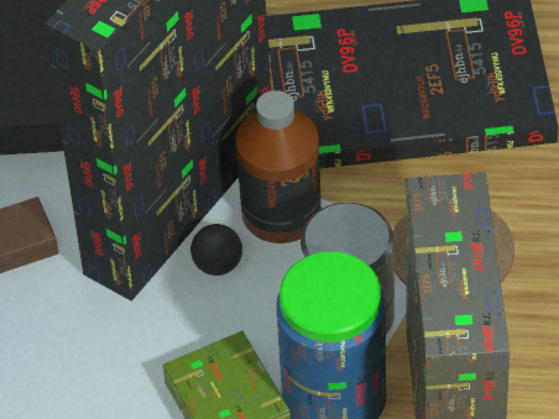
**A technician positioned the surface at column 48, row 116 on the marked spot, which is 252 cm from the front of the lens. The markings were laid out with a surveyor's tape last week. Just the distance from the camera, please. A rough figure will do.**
252 cm

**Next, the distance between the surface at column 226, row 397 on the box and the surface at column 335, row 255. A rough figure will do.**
17 cm

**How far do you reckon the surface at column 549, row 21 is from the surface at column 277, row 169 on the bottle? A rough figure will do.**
37 cm

